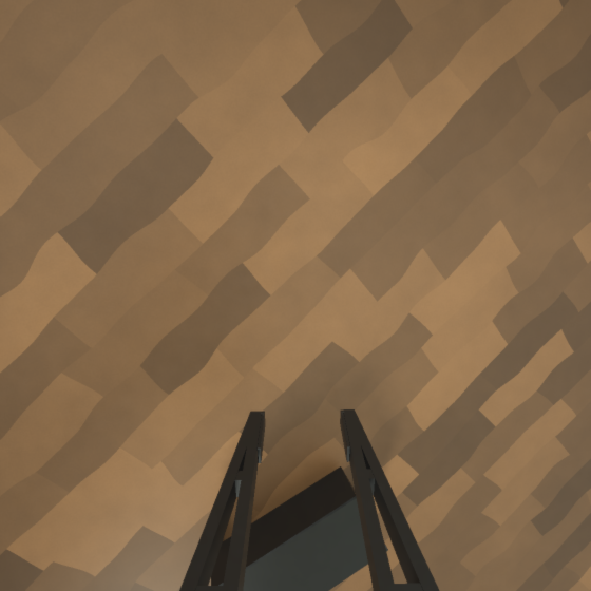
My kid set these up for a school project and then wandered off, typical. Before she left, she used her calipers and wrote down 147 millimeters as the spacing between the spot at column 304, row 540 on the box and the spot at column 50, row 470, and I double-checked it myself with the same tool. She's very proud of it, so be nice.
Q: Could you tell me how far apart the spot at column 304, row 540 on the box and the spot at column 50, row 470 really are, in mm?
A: No need to estimate: it's 147 millimeters.
